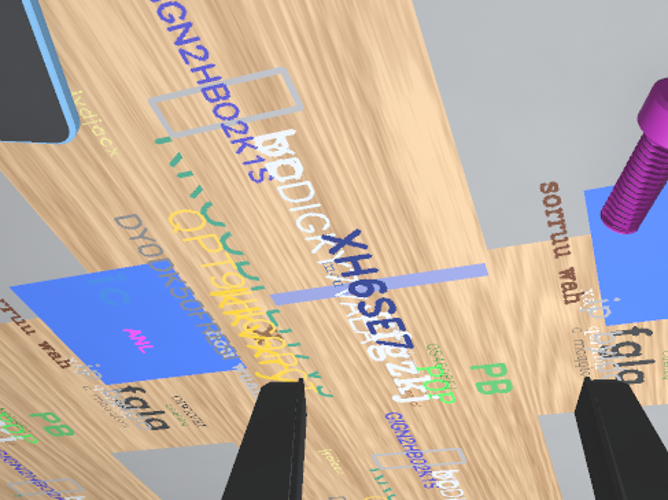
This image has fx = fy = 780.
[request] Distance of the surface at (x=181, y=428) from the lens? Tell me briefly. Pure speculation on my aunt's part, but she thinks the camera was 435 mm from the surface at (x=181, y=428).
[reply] 482 mm.
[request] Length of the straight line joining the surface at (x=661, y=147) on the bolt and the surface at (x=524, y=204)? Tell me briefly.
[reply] I'd say 64 mm.
